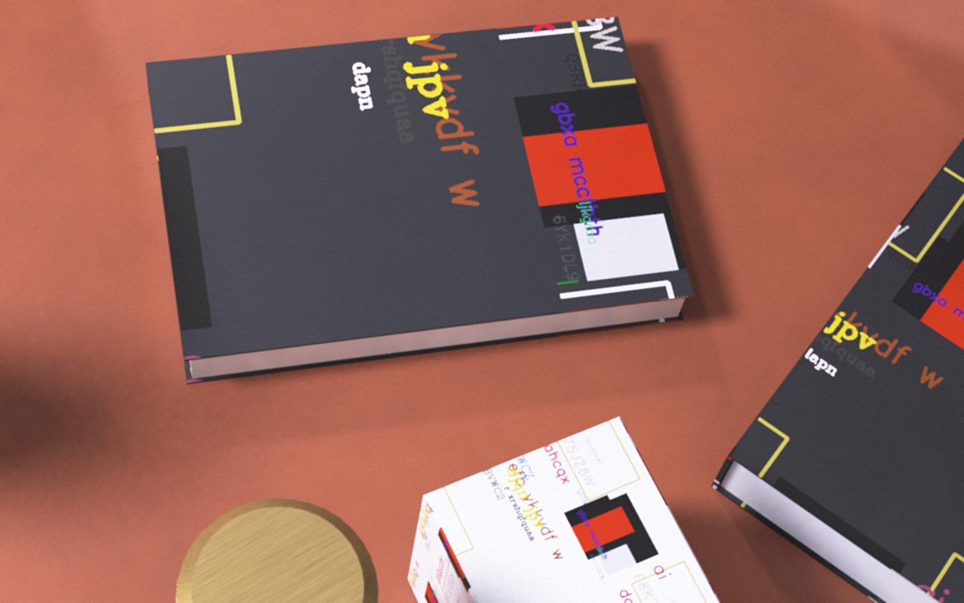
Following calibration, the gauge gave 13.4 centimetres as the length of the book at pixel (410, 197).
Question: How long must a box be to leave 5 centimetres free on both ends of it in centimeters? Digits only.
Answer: 23.4

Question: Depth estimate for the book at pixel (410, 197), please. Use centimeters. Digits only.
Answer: 50.1

